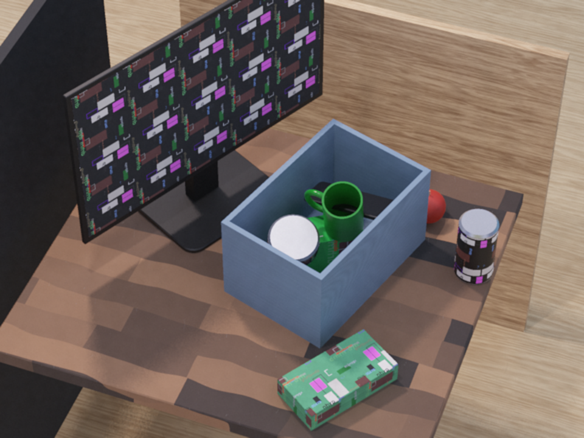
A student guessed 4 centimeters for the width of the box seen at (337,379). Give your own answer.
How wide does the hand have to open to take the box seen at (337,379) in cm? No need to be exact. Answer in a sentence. The width of the box seen at (337,379) is 10 centimeters.
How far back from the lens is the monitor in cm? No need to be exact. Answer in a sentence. The monitor has a depth from the camera of 282 centimeters.
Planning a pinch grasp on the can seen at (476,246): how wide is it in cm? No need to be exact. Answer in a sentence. The span of the can seen at (476,246) from edge to edge is 7 centimeters.
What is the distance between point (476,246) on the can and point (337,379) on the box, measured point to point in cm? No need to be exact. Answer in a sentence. The Euclidean distance from point (476,246) on the can to point (337,379) on the box measures 33 centimeters.
